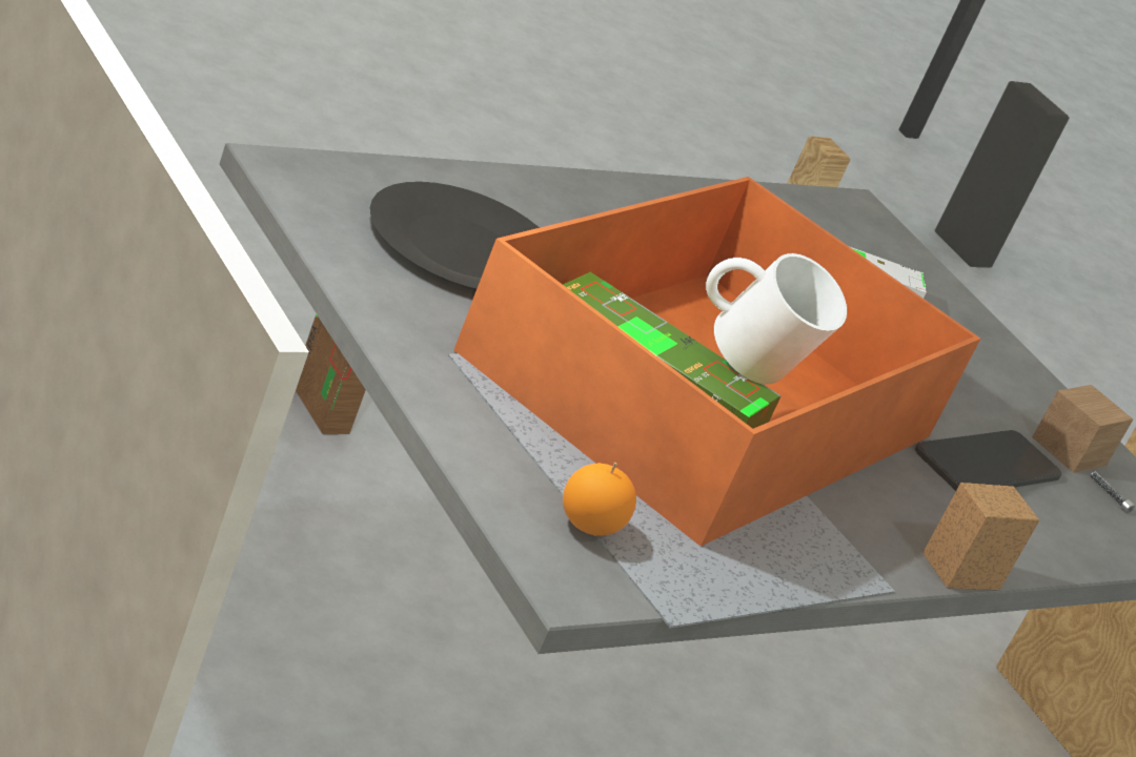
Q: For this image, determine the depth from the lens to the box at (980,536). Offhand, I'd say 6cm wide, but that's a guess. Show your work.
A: Actual size ~ 7.7 cm
Opposite edges: (943, 516), (1018, 558)
Size in the image = sqrt((1018 - 943)**2 + (558 - 516)**2) = 86 px
Focal length ~ 2150 px
Distance from the camera = focal length * actual size / size in the image = 2150 * 7.7 / 86 = 192.5 cm
